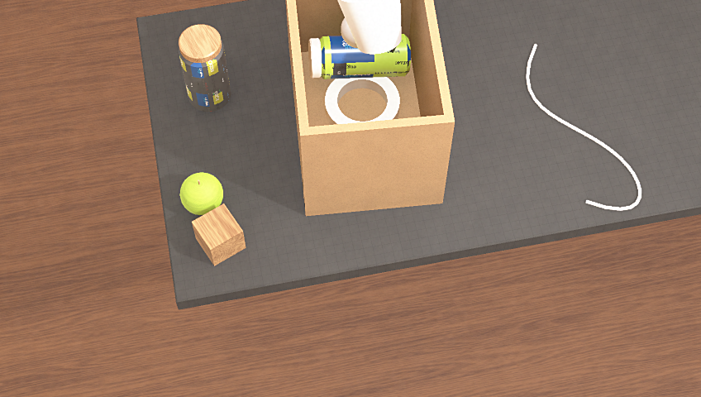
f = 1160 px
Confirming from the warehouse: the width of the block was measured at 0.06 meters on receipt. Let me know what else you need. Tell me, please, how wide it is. 0.06 meters
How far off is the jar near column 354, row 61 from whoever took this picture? 1.67 meters
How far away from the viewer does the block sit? 1.57 meters
